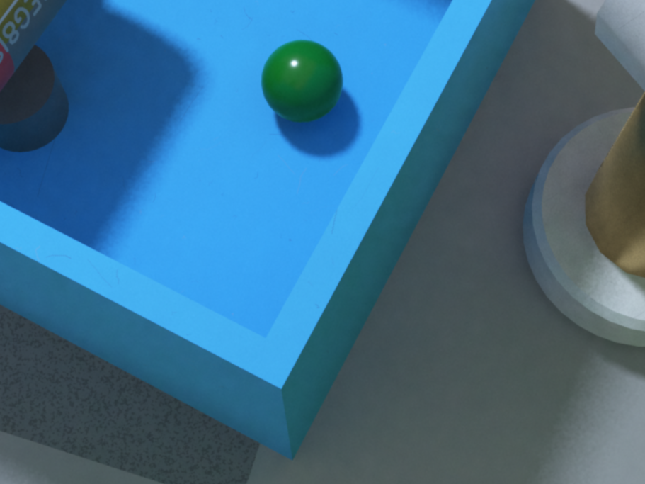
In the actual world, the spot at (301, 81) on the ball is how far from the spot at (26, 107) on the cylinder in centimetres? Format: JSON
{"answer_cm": 14}
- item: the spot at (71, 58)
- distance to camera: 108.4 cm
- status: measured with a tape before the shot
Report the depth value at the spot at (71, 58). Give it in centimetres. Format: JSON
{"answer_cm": 108.4}
